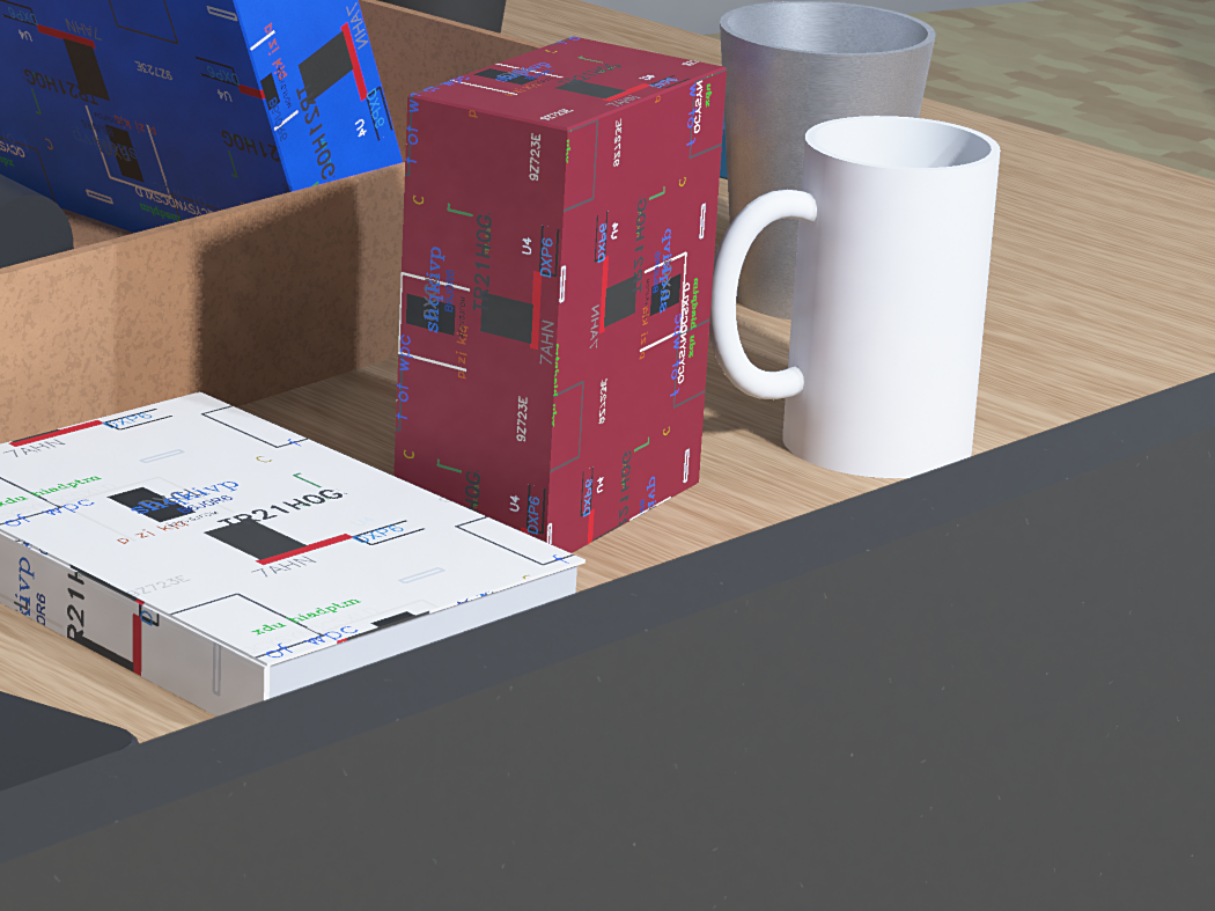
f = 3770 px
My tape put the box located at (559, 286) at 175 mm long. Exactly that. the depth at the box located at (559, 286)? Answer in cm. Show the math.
Physical size = 17.5 cm (from the question)
Opposite edges: (536, 537), (570, 37)
Apparent size = sqrt((570 - 536)**2 + (537 - 37)**2) = 501 px
Distance = focal length * physical size / apparent size = 3770 * 17.5 / 501 = 131.7 cm
